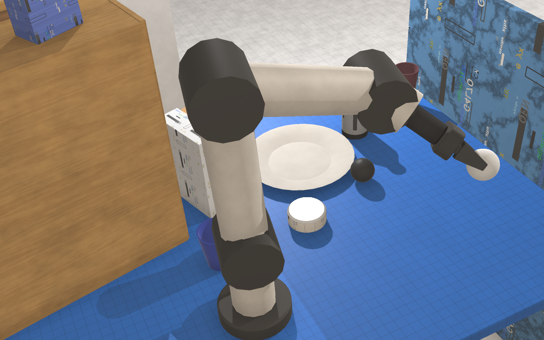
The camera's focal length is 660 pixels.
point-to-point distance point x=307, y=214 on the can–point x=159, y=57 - 1.361 meters
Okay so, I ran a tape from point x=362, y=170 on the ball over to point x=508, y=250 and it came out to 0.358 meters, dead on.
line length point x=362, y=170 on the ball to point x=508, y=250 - 0.358 meters
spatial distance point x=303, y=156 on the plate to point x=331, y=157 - 0.07 meters
